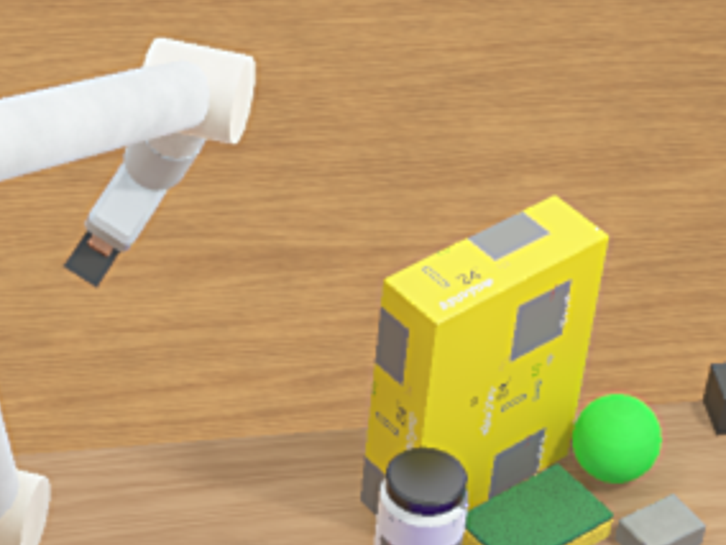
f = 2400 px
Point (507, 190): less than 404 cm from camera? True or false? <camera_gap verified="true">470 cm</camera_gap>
False.
